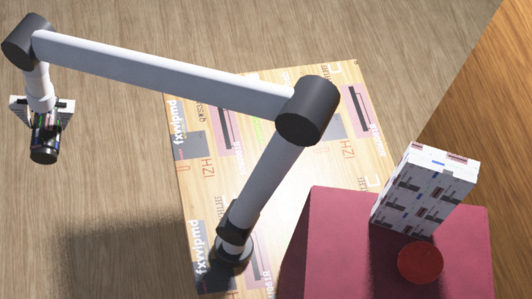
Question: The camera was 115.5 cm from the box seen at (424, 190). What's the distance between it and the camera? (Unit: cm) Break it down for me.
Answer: Depth ≈ 115.5 cm (as stated)
Answer: 115.5 cm
